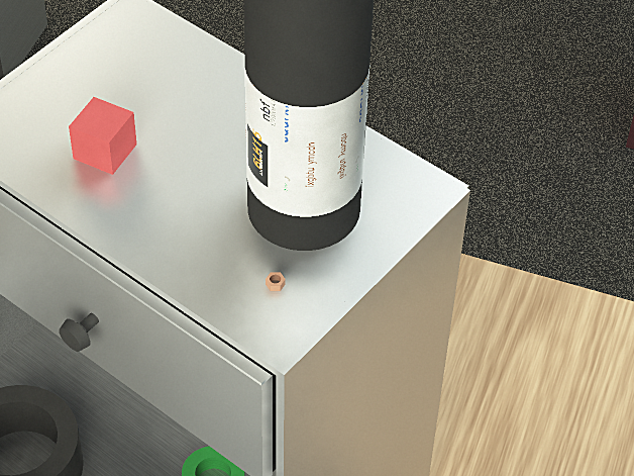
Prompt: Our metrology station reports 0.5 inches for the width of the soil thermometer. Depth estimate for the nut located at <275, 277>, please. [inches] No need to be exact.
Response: 46

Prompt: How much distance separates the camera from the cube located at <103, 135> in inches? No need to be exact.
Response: 48

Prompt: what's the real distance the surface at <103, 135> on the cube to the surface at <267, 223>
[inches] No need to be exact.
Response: 6

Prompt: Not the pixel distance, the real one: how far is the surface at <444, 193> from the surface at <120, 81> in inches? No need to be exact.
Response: 11

